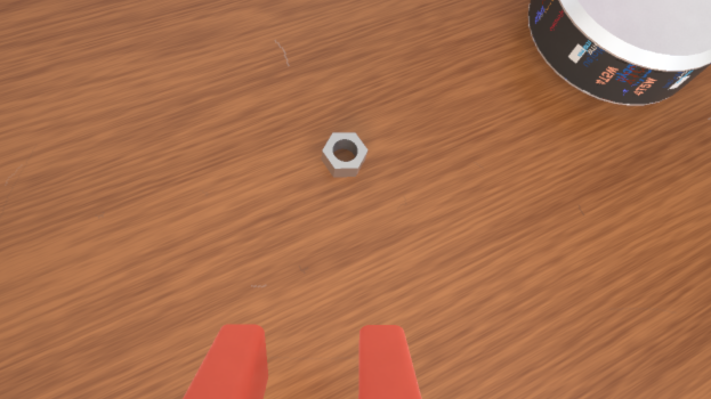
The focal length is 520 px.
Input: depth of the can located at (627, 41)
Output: 8.4 inches
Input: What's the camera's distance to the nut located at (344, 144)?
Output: 8.5 inches
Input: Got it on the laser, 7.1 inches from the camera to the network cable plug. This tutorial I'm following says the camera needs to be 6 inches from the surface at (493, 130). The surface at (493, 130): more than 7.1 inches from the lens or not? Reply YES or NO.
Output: YES
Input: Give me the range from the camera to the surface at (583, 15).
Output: 8.6 inches
